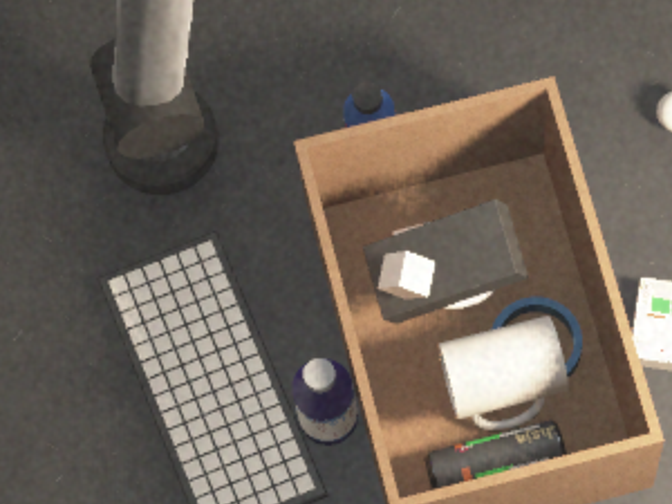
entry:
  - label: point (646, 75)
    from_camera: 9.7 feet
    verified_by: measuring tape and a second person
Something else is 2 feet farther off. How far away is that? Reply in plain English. That would be 11.7 feet.
